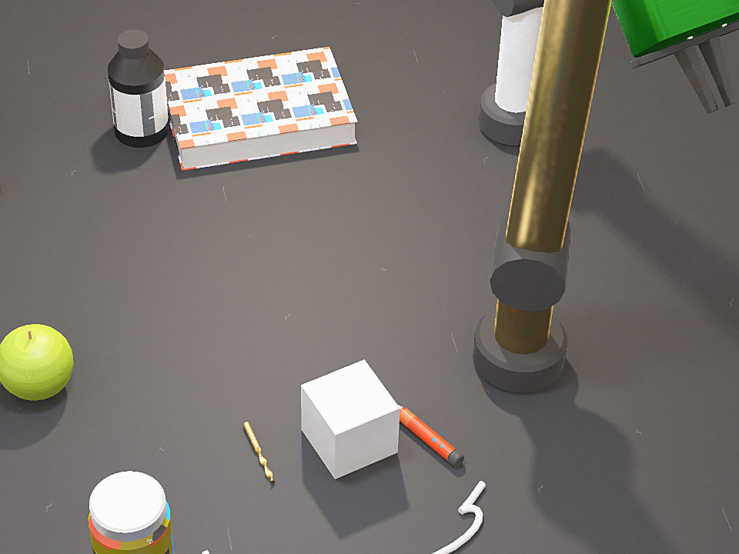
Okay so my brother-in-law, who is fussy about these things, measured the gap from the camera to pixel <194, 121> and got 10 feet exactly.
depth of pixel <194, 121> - 10 feet
